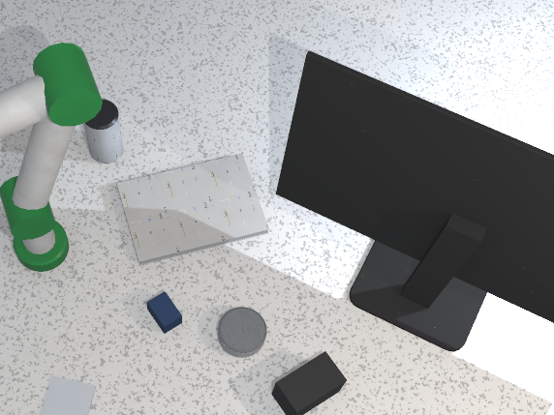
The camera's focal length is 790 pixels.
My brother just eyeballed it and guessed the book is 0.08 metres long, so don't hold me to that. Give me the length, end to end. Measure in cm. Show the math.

Depth ~ 148.2 cm
Edges: (128, 224), (256, 192)
Apparent span = sqrt((256 - 128)**2 + (224 - 192)**2) = 132 px
True span = depth * apparent span / focal length = 148.2 * 132 / 790 = 24.8 cm
